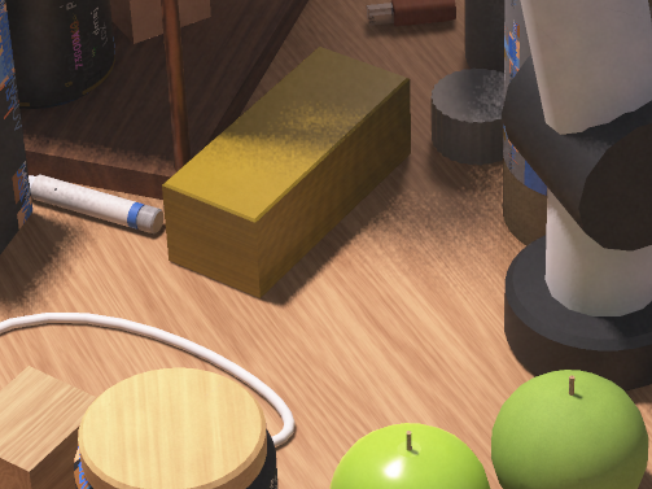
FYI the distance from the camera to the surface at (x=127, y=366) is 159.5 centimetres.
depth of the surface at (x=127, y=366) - 159.5 centimetres
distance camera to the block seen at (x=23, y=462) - 143.5 centimetres
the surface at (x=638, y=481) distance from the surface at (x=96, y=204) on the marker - 42.5 centimetres
